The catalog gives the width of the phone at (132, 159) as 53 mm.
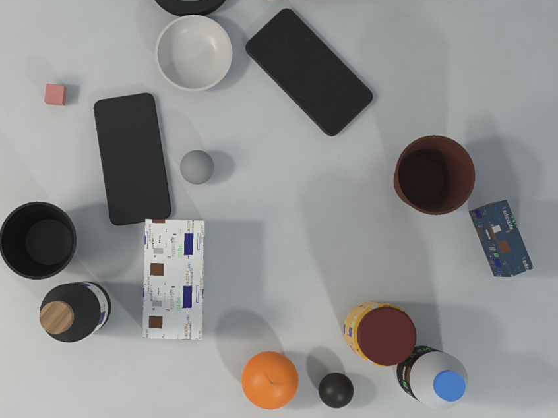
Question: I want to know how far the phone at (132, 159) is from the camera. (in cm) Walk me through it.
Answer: Physical size ≈ 5.3 cm, as given
Edge pixels: (102, 163), (162, 154)
Size in the image = sqrt((162 - 102)^2 + (163 - 154)^2) = 61 px
Focal length ≈ 1030 px
Depth = focal length * physical size / size in the image = 1030 * 5.3 / 61 = 89.5 cm
